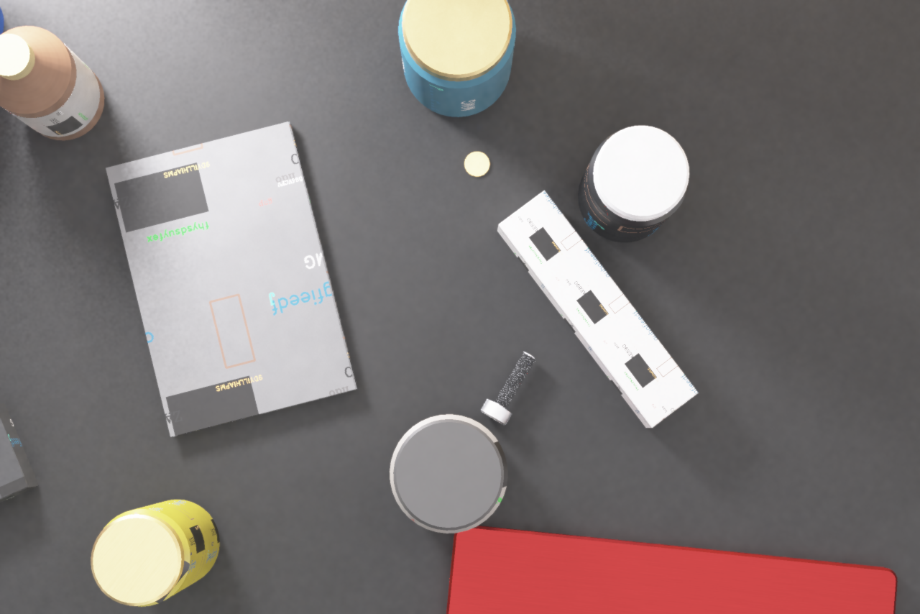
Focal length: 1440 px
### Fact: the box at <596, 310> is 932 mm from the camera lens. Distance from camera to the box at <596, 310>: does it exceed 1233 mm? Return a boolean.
false

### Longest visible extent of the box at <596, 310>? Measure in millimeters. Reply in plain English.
164 mm.

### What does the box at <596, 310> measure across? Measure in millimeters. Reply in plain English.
41 mm wide.

